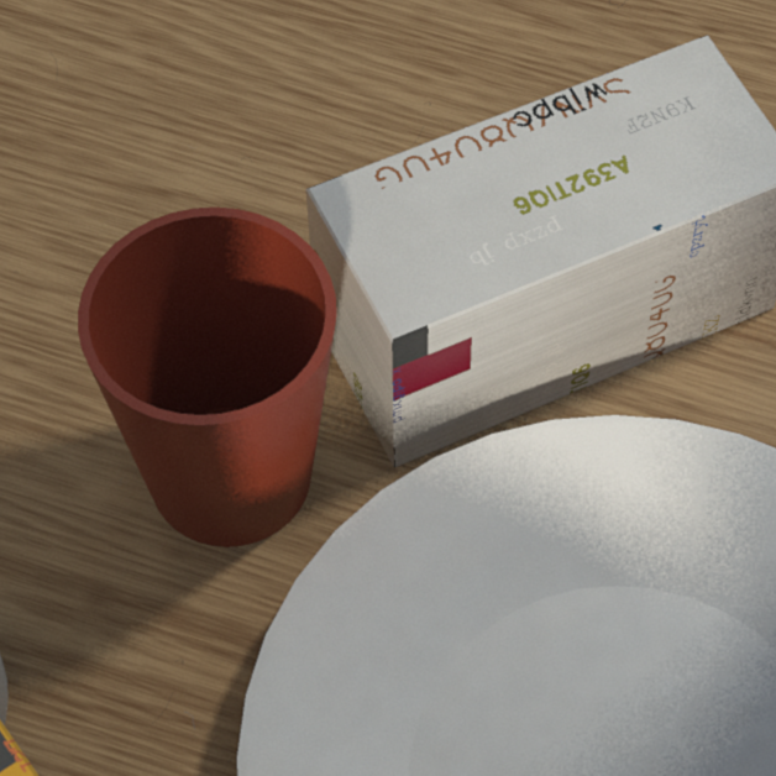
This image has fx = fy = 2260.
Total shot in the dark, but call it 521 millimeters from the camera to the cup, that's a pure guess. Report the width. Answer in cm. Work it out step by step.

Distance: about 61.9 cm
Edge pixels: (116, 423), (335, 318)
Apparent size = sqrt((335 - 116)^2 + (423 - 318)^2) = 243 px
True size = distance * apparent size / focal length = 61.9 * 243 / 2260 = 6.7 cm
